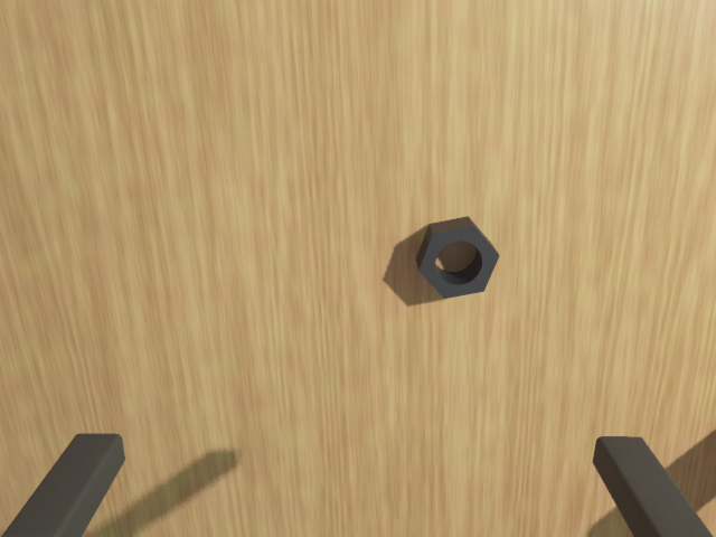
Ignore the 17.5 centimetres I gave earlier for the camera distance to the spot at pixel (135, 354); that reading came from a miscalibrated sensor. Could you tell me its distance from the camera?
24.4 centimetres
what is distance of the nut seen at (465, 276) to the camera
22.2 centimetres
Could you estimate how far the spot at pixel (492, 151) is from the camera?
21.4 centimetres
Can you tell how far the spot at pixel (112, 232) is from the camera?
22.6 centimetres
